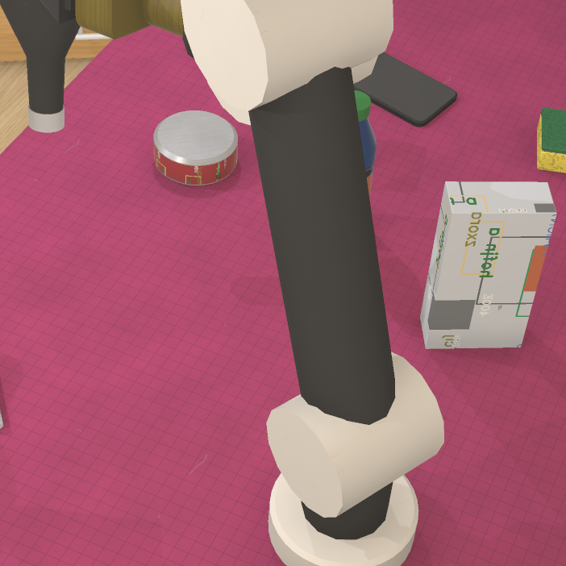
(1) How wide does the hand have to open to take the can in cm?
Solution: Approximately 8 cm.
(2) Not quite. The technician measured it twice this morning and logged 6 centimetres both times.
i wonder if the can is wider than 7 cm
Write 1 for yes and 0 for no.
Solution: 0
